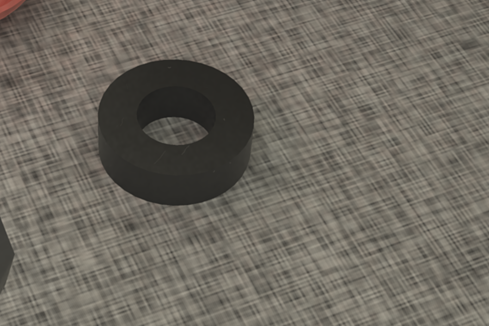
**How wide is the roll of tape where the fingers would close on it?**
6.2 centimeters.

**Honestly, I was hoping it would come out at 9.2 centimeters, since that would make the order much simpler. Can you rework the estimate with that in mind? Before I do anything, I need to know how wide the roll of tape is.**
6.2 centimeters.

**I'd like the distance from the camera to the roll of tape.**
49.2 centimeters.

